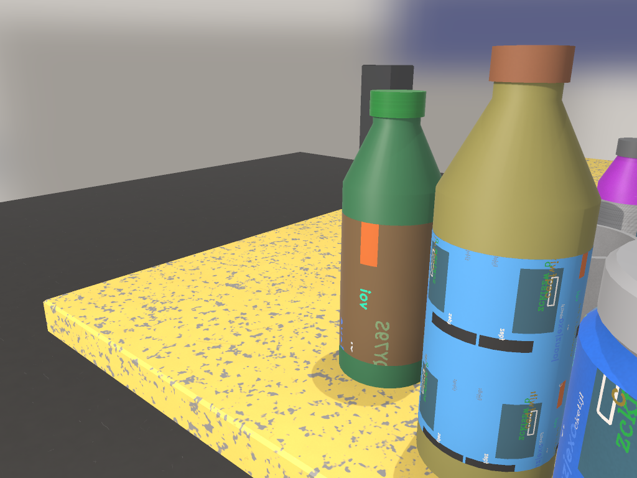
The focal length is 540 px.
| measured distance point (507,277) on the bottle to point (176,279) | 331 millimeters |
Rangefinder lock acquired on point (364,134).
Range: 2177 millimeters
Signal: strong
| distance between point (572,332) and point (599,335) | 104 millimeters |
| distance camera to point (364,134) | 2177 millimeters |
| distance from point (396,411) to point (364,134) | 1959 millimeters |
